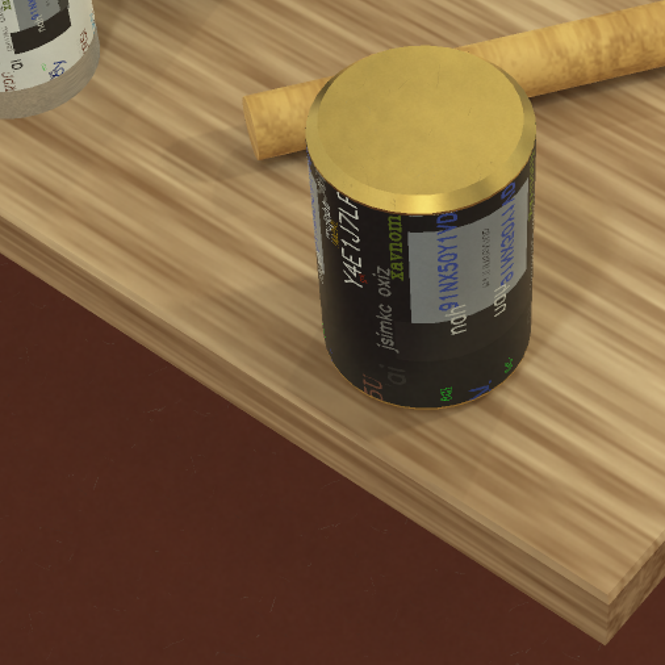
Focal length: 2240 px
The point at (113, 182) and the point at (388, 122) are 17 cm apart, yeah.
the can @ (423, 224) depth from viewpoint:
69 cm
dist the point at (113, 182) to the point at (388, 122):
17 cm
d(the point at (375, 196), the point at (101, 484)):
115 cm
